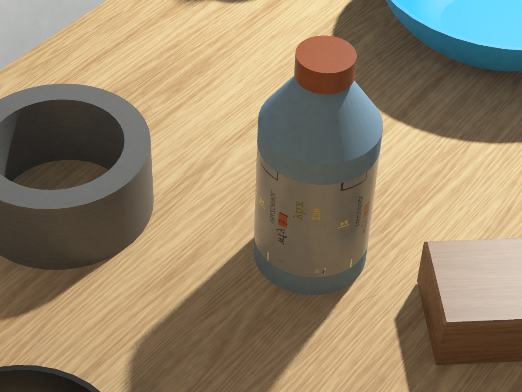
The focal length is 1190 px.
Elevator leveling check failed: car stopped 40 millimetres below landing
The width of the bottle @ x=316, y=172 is 63 millimetres.
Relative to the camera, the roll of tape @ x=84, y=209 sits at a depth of 638 millimetres.
